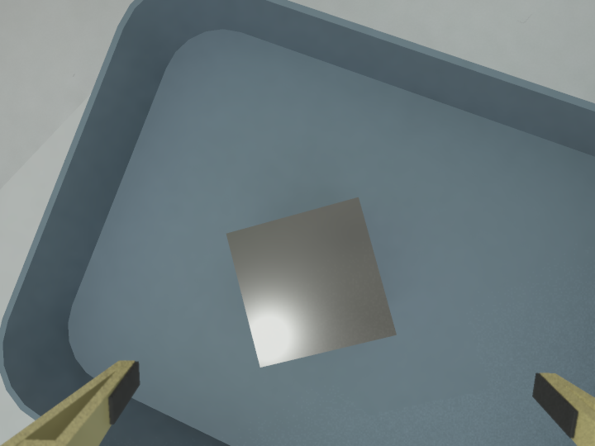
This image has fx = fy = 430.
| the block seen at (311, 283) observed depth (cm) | 16.7 |
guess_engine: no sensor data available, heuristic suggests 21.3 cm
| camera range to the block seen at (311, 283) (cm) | 16.7 |
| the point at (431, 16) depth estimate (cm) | 22.5 |
